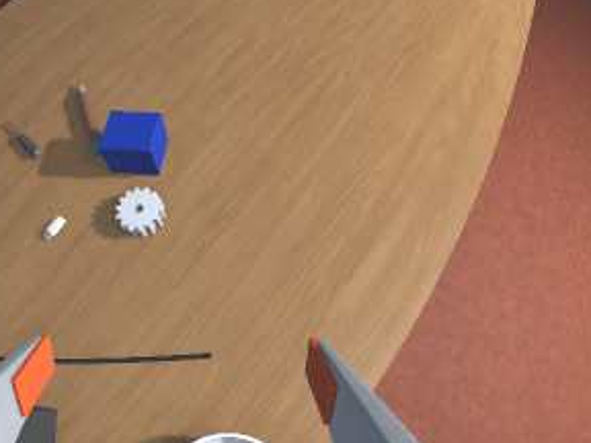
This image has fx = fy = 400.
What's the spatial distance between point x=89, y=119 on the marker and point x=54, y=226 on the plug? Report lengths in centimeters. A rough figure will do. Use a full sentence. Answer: The Euclidean distance from point x=89, y=119 on the marker to point x=54, y=226 on the plug measures 13 centimeters.
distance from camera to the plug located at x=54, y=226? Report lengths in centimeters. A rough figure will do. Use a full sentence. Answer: The plug located at x=54, y=226 has a depth from the camera of 36 centimeters.
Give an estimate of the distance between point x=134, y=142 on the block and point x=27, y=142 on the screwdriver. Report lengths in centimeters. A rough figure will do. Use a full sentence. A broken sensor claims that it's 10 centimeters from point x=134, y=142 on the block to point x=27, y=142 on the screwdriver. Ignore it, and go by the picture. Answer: As the crow flies, point x=134, y=142 on the block to point x=27, y=142 on the screwdriver is 16 centimeters.
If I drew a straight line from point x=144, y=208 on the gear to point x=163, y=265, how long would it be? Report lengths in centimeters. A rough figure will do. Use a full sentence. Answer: Measured point to point, point x=144, y=208 on the gear and point x=163, y=265 are 6 centimeters apart.
